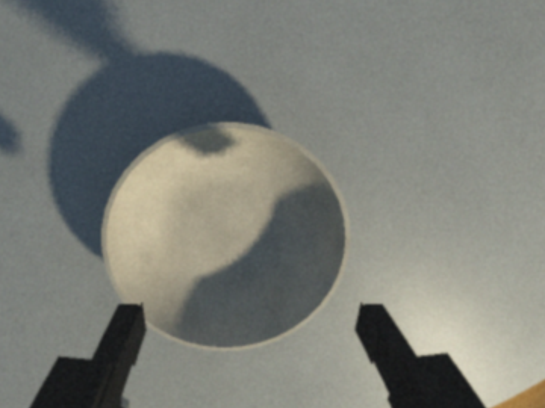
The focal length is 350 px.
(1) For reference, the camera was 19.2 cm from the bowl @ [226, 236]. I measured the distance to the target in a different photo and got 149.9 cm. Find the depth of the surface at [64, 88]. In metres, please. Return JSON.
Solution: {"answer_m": 0.157}
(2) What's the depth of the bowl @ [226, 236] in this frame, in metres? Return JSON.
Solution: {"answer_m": 0.192}
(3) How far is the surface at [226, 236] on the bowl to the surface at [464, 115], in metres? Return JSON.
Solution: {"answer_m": 0.163}
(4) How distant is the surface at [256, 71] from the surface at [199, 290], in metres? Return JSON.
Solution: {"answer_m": 0.126}
